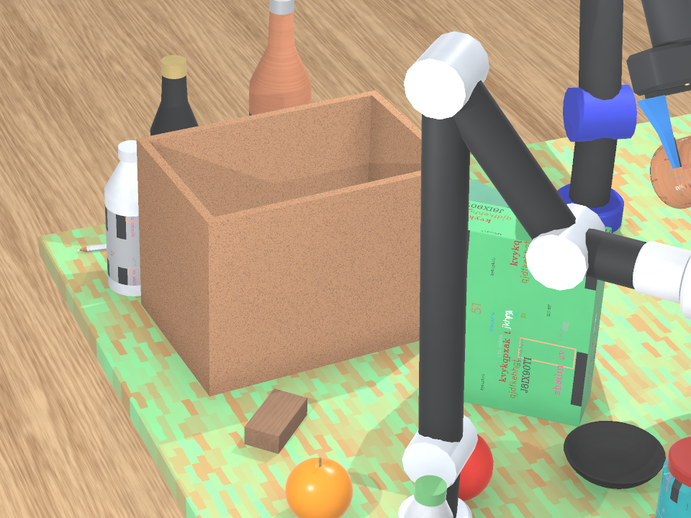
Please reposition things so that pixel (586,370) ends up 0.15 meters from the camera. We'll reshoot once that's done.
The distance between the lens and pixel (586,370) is 1.96 meters.
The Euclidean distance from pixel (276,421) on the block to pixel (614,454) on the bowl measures 0.36 meters.
